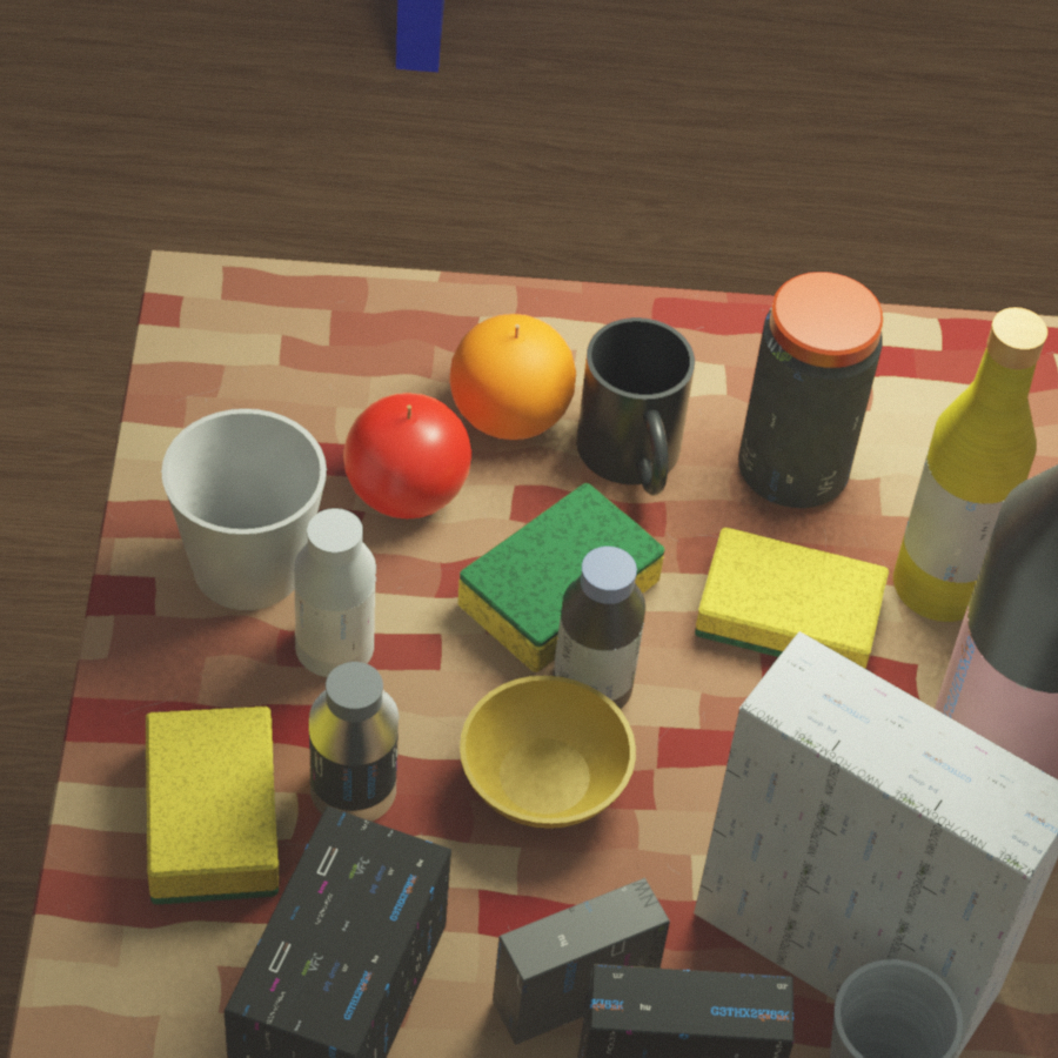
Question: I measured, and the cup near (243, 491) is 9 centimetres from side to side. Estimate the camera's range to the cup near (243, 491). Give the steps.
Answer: Physical span = 9.0 cm (your figure)
Opposite edges: (179, 531), (324, 482)
Apparent span = √((324 - 179)² + (531 - 482)²) = 153 px
Focal length ≈ 2540 px
Distance = focal length · physical span / apparent span = 2540 · 9.0 / 153 = 149.4 cm
